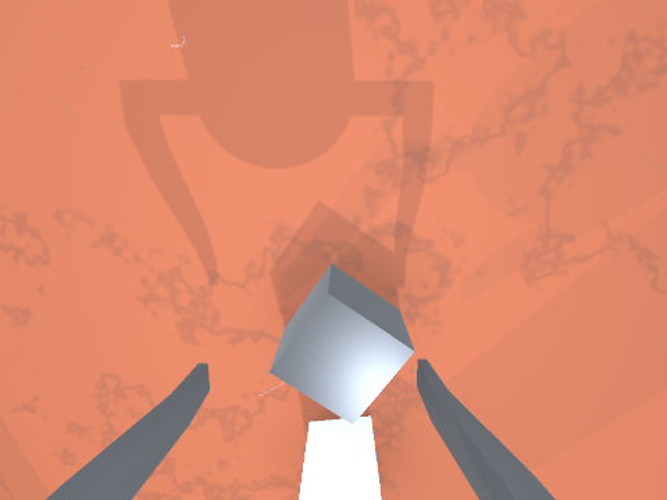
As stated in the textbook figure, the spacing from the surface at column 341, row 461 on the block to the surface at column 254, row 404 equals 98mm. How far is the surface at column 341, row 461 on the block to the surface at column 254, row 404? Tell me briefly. Straight line: 98mm.
